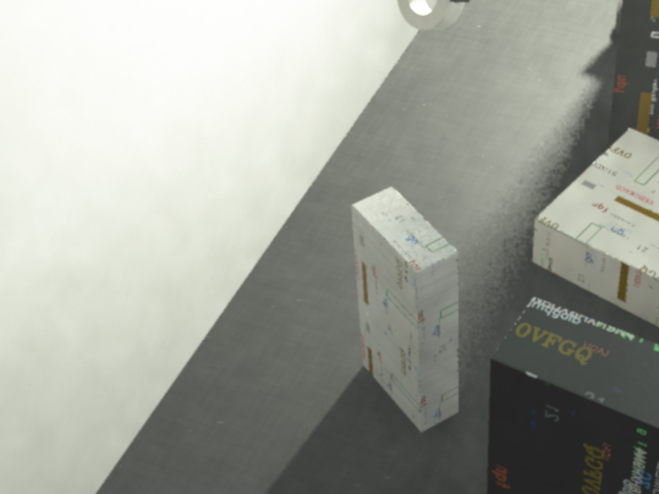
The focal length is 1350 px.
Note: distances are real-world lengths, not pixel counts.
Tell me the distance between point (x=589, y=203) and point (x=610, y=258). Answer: ~2.7 in
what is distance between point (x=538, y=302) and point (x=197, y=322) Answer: ~35 in
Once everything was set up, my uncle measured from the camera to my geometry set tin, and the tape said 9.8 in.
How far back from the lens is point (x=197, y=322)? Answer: ~68.6 in
